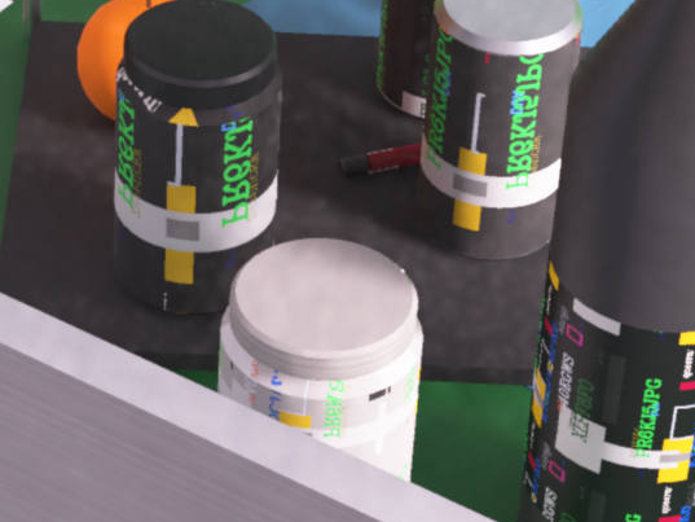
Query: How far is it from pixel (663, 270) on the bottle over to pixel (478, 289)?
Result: The distance is about 0.9 feet.
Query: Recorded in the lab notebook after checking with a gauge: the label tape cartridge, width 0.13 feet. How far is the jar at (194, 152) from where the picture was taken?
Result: 4.5 feet, roughly.
